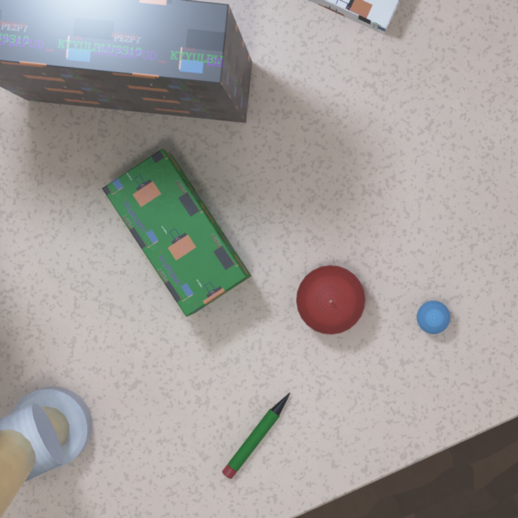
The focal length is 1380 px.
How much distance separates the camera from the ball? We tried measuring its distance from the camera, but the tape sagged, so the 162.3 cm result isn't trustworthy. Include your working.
Physical size ~ 2.9 cm
Edge pixels: (417, 317), (450, 317)
Size in the image = 450 - 417 = 33 px
Depth = focal length * physical size / size in the image = 1380 * 2.9 / 33 = 121.3 cm
